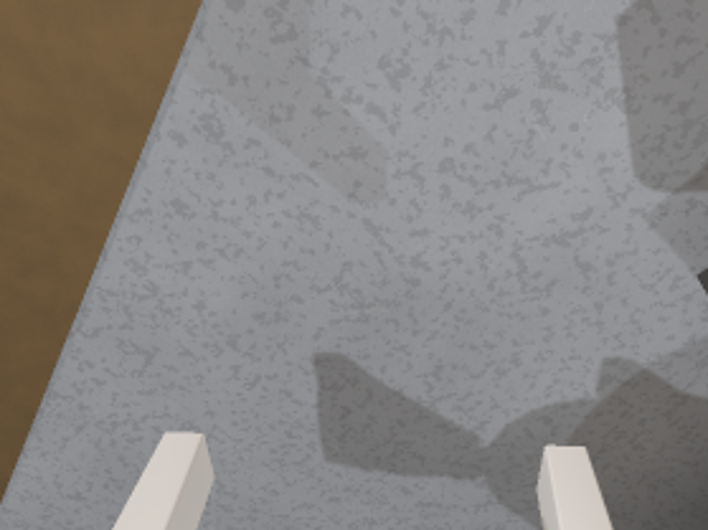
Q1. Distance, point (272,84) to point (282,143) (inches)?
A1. 0.6 in

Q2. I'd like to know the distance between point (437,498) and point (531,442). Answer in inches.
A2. 1.8 in

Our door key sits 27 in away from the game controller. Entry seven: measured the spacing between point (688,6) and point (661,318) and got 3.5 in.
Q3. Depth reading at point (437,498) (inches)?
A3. 9.7 in

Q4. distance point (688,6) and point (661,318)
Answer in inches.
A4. 3.5 in

